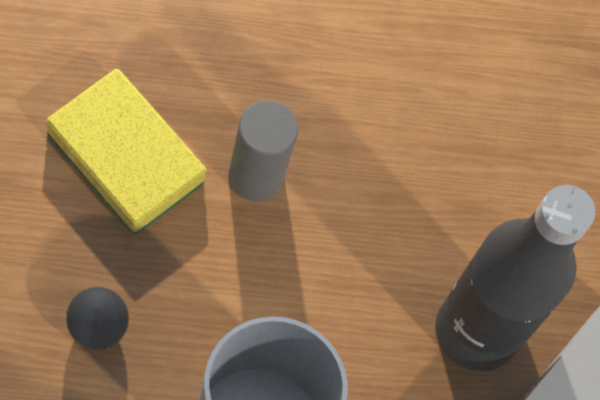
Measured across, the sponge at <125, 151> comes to 7 centimeters.
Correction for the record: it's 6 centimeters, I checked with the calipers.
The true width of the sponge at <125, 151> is 6 centimeters.
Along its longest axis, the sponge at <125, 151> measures 9 centimeters.
